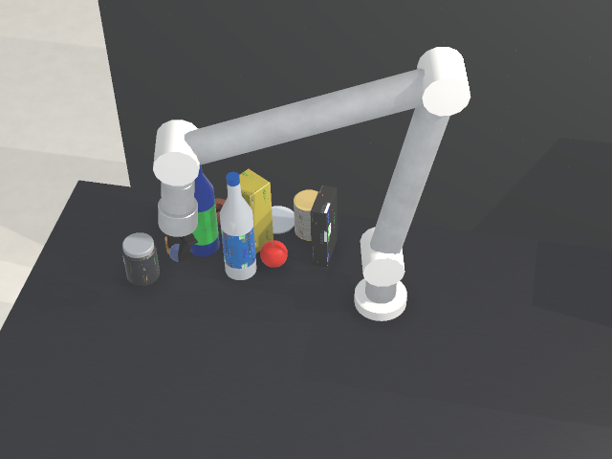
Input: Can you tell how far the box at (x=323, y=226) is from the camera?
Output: about 2.63 m
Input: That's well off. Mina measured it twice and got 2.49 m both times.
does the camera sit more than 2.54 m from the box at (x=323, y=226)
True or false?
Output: false
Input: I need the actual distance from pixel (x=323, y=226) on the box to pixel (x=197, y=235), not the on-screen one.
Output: about 0.3 m
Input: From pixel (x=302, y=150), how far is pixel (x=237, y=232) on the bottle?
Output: about 0.62 m
